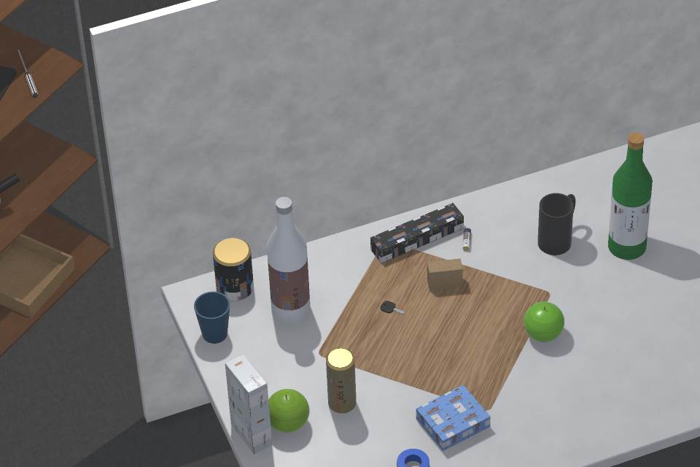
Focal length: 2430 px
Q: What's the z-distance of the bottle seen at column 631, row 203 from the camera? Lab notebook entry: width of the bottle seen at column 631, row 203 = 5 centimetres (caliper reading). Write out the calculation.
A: Actual size = 5.0 cm (as stated)
Endpoints: (612, 194), (650, 197)
Apparent size = √((650 - 612)² + (197 - 194)²) = 38 px
Distance = focal length · actual size / apparent size = 2430 · 5.0 / 38 = 319.7 cm
